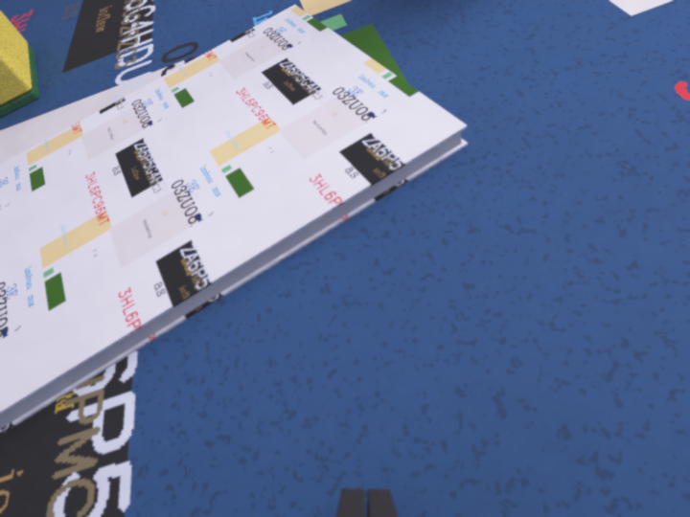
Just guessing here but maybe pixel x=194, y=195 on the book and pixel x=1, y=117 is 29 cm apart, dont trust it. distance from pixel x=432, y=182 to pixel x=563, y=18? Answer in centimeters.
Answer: Approx. 12 cm
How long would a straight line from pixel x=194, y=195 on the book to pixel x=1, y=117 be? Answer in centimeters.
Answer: Approx. 21.7 cm
